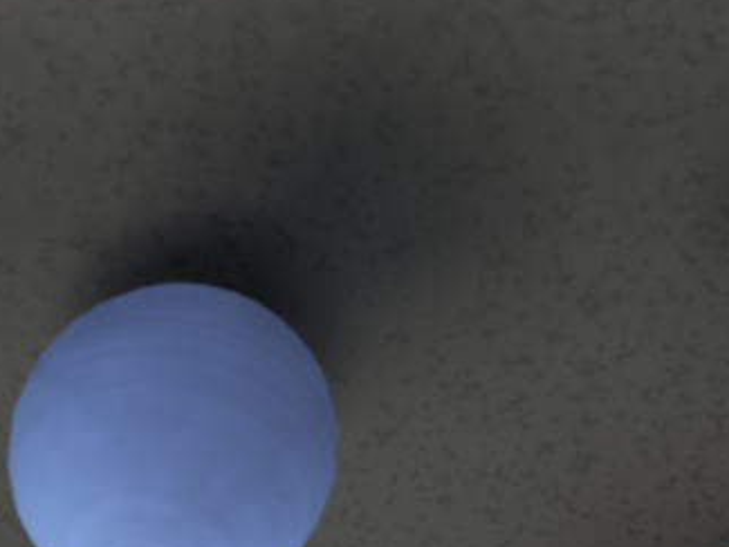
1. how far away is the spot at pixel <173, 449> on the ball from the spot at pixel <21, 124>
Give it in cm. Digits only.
5.1
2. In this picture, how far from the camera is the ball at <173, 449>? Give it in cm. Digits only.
11.7
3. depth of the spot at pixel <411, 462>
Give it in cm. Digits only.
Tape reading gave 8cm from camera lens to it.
8
